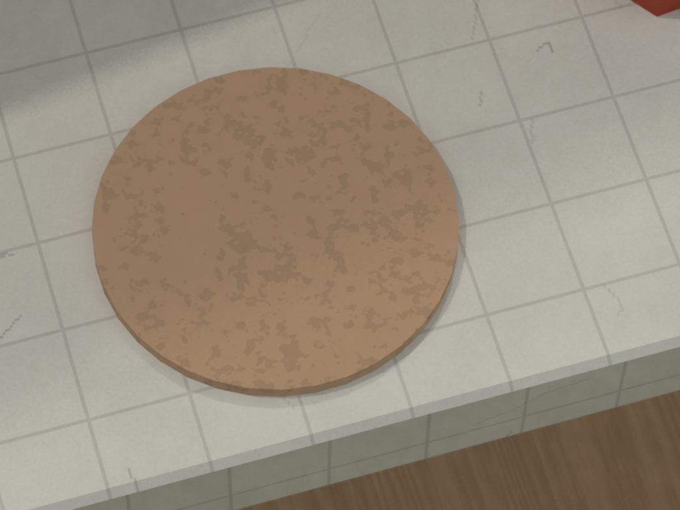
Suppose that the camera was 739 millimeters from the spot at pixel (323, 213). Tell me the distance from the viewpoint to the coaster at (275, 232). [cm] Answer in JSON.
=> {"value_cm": 73.6}
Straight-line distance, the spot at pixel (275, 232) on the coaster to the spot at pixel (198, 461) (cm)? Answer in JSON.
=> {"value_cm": 6.2}
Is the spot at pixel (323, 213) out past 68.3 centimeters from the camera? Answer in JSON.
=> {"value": true}
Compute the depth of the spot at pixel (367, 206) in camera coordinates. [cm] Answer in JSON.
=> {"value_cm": 74}
